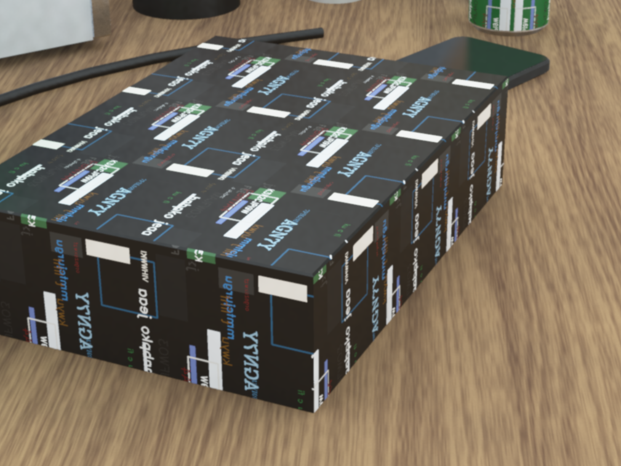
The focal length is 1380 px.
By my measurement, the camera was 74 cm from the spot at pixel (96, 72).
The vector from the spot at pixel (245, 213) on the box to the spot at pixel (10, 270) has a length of 9 cm.
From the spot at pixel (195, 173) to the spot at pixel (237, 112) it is 6 cm.
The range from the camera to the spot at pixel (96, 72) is 74 cm.
